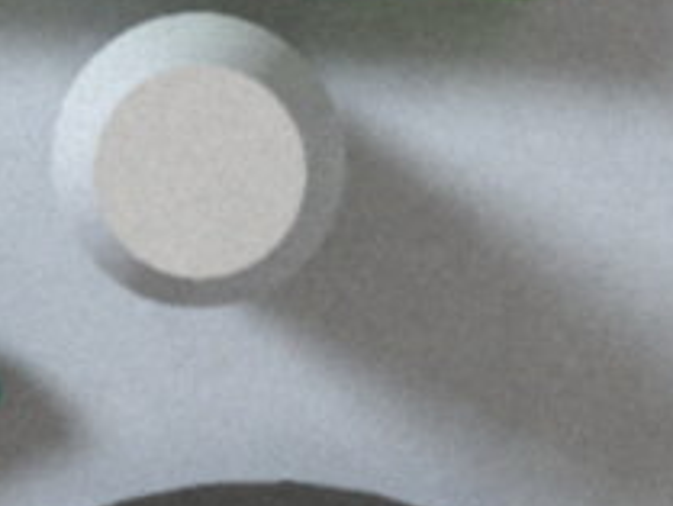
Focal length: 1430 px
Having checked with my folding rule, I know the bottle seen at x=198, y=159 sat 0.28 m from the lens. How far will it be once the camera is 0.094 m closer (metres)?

0.186 m

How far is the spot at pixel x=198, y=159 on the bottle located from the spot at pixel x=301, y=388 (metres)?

0.186 m

